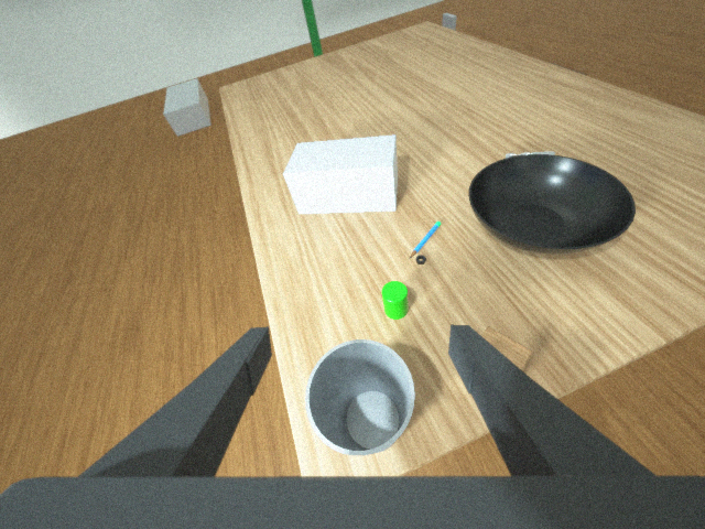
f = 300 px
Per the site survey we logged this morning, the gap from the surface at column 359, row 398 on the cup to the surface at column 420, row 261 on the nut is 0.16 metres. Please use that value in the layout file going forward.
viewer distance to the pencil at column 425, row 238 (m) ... 0.357
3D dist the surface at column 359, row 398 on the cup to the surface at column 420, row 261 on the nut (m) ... 0.16
